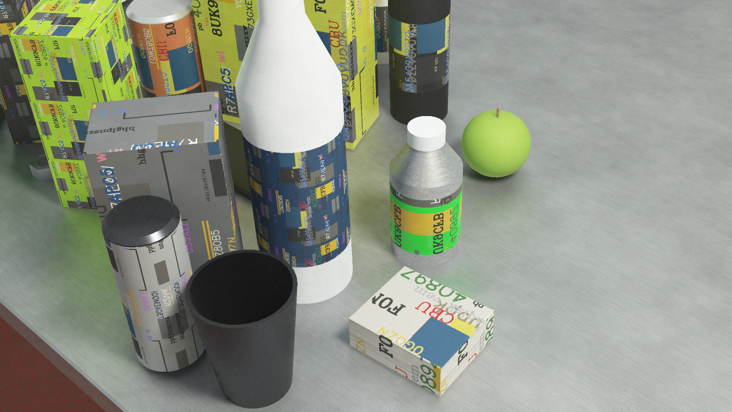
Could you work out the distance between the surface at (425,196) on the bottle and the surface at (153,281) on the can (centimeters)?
22.2
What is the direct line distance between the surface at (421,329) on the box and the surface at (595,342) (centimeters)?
13.7
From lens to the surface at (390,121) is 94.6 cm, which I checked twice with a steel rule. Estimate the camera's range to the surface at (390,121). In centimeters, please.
94.6
